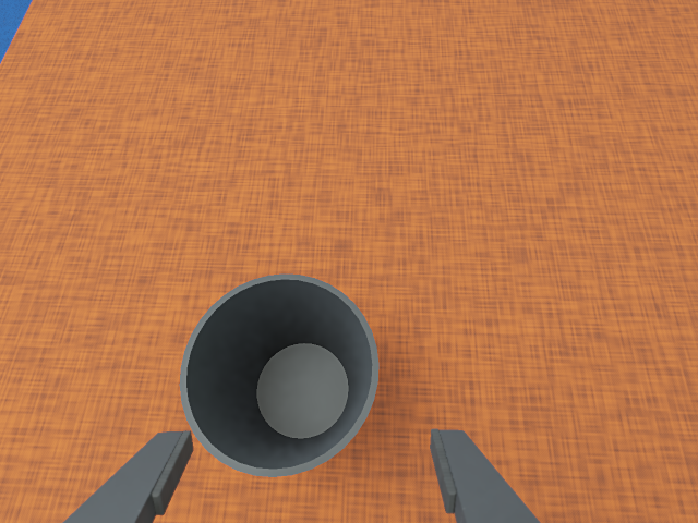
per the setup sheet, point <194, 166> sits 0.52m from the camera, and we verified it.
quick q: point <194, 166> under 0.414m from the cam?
no
